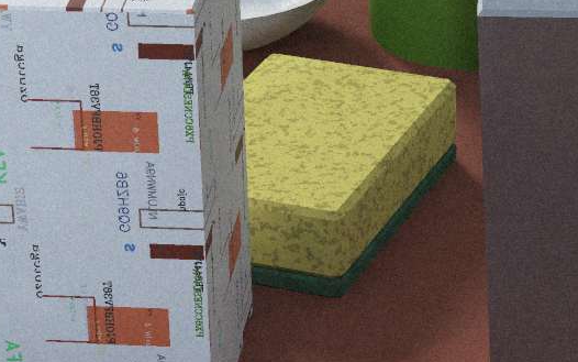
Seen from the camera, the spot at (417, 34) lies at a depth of 40.1 in.
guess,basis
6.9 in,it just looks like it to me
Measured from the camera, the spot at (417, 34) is 40.1 in away.
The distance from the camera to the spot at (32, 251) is 30.9 in.
